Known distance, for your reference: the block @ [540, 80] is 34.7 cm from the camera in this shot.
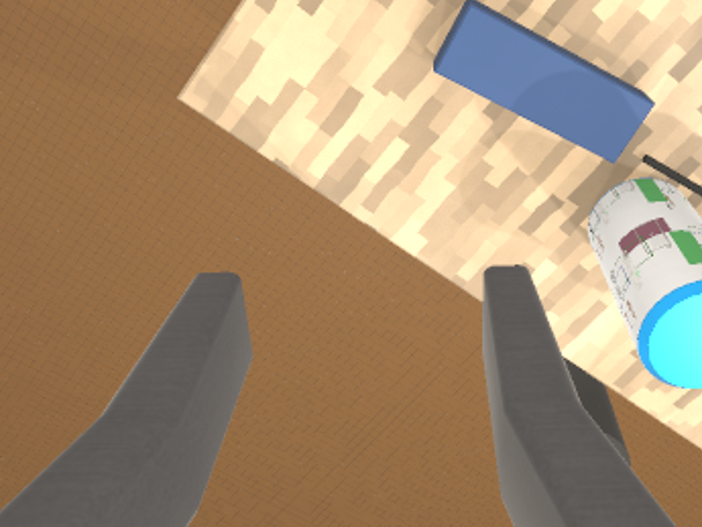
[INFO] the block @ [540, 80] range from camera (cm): 34.7
